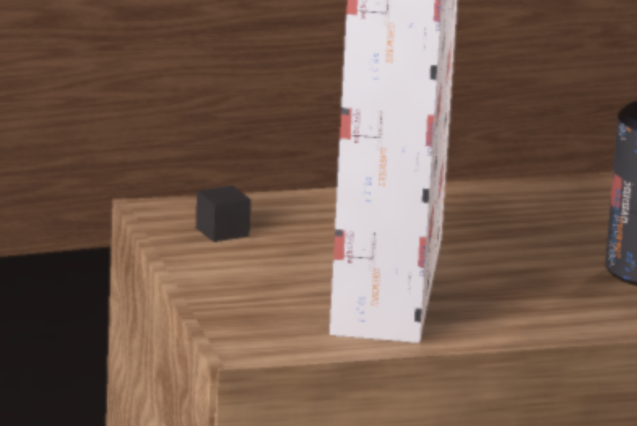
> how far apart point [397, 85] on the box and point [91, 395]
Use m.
2.11 m
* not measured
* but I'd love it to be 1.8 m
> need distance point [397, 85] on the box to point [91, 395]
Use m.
2.11 m
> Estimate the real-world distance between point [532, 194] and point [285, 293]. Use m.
0.28 m
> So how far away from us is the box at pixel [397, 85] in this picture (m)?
2.45 m
